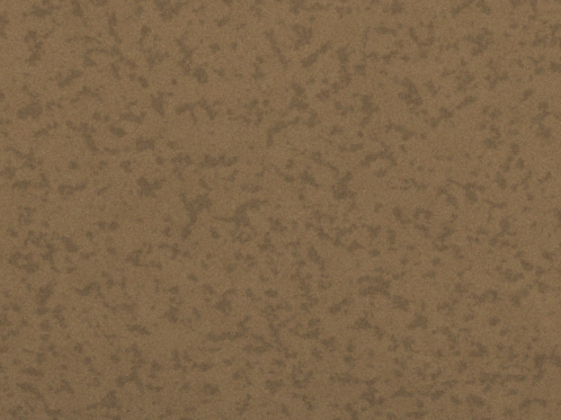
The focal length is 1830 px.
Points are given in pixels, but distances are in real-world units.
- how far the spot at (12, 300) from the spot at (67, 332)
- ~1.2 centimetres
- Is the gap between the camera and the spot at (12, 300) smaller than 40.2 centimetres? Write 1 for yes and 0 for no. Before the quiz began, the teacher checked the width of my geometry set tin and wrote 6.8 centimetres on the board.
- 1
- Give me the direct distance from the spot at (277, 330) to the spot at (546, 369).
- roughly 5.1 centimetres
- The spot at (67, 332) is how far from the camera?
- Close to 34.4 centimetres.
